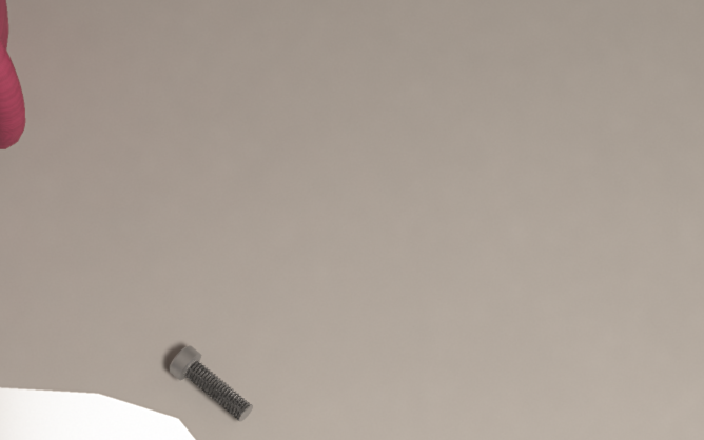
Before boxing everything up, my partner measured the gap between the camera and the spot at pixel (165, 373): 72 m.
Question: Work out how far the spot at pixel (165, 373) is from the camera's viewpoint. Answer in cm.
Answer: I think there's been a mix-up: it looks like 72 centimetres, not 72 m.

